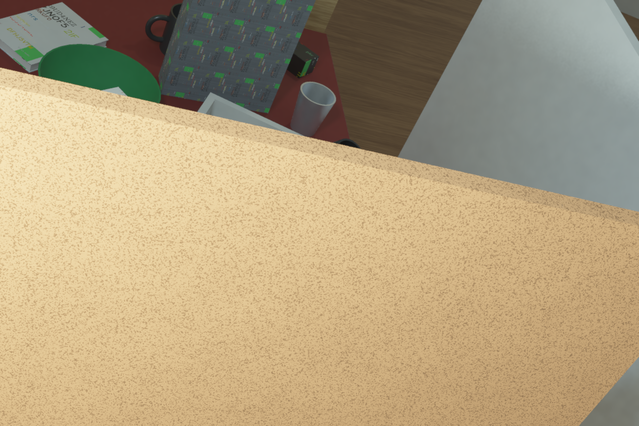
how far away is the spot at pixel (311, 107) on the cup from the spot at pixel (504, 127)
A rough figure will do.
about 15 in

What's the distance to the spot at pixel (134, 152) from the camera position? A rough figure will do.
about 30 in

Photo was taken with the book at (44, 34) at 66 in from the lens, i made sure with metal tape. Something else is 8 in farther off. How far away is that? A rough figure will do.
74 in

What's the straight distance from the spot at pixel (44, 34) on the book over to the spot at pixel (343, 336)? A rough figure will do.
about 39 in

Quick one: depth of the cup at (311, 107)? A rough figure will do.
about 67 in

